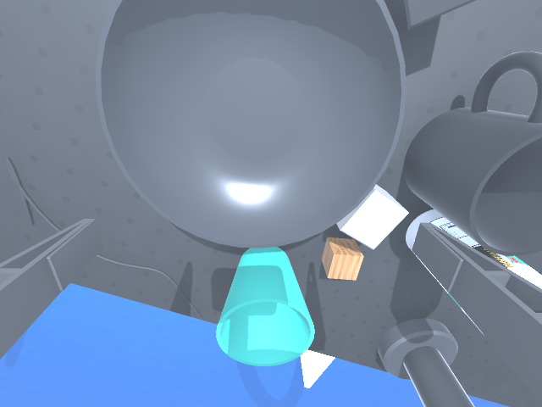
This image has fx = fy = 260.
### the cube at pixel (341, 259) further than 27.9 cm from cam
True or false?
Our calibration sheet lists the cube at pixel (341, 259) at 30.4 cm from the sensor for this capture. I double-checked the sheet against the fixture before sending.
true

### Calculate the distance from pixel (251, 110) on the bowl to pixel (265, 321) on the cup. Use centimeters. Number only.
23.7

